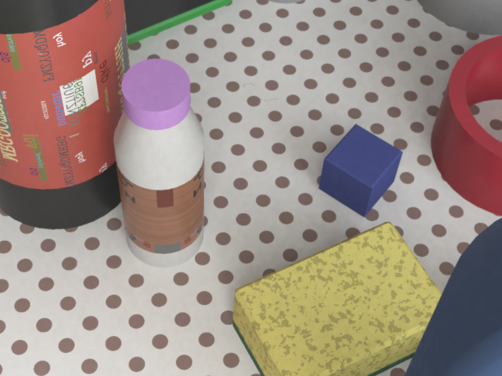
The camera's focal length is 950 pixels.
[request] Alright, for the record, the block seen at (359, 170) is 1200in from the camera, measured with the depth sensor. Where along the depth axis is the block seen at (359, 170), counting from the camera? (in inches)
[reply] 1200in can't be right. It looks like about 20in.
